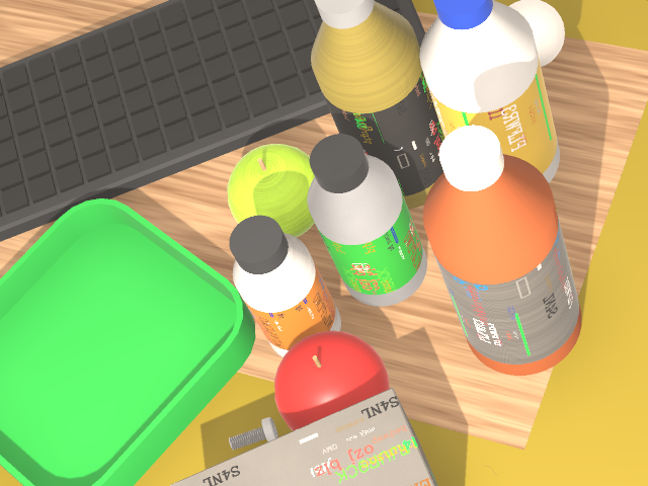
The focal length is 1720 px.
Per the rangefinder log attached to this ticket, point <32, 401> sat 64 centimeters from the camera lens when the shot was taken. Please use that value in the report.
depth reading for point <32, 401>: 64 centimeters
